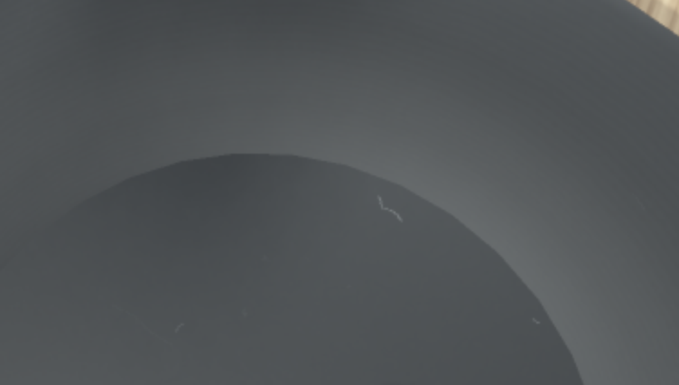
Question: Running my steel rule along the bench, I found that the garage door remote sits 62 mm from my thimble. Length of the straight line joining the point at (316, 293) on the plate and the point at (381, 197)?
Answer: Somewhere around 23 mm.

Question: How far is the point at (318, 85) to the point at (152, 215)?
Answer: roughly 43 mm

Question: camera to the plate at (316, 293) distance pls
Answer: Approximately 183 mm.

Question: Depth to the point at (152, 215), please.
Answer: Close to 189 mm.

